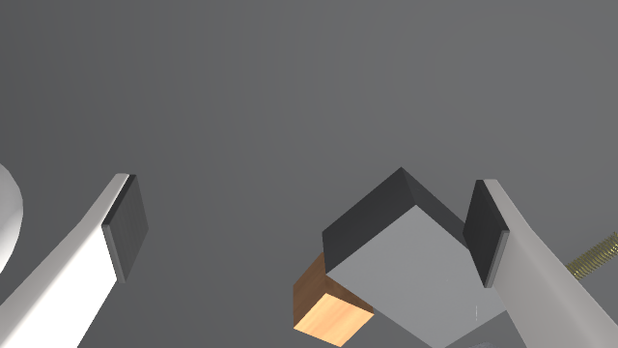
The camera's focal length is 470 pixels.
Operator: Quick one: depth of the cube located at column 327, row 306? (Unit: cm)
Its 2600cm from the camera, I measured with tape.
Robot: I think there's been a mix-up: it looks like 17.4cm, not 2600cm.
